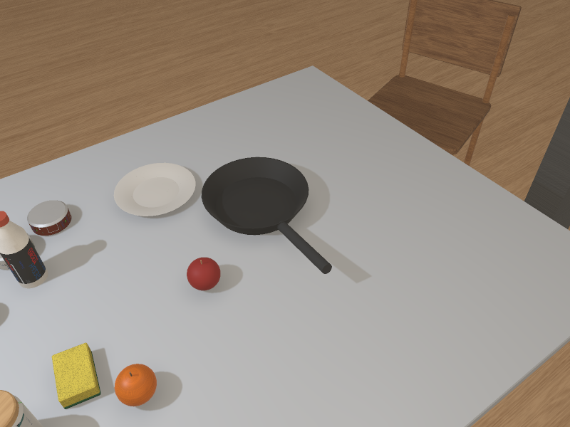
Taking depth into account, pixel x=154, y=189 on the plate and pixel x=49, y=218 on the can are 23.6 cm apart.
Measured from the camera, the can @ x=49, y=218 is 106.7 cm away.
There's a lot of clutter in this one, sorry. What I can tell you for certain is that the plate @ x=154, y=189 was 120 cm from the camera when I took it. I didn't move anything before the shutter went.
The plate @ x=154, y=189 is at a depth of 120 cm.
